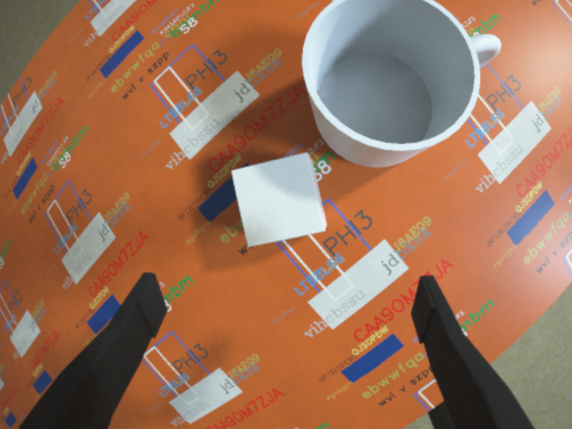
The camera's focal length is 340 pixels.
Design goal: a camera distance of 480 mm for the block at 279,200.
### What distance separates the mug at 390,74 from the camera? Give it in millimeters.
213 mm

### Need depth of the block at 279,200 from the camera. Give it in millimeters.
187 mm

